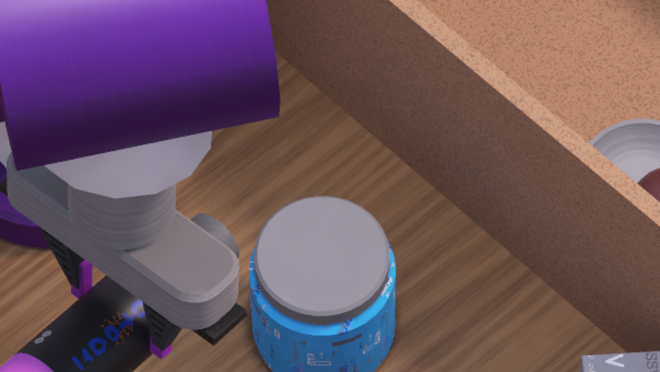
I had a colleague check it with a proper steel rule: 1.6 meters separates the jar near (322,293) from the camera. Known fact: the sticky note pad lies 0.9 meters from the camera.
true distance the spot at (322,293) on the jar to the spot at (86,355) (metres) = 0.3
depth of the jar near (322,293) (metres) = 1.6
